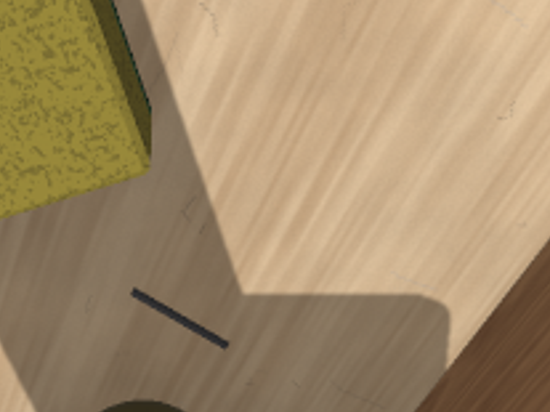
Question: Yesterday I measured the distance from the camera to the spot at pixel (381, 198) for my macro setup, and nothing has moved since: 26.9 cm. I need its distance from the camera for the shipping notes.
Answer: 26.9 cm.

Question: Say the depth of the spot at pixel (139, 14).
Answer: 22.8 cm.

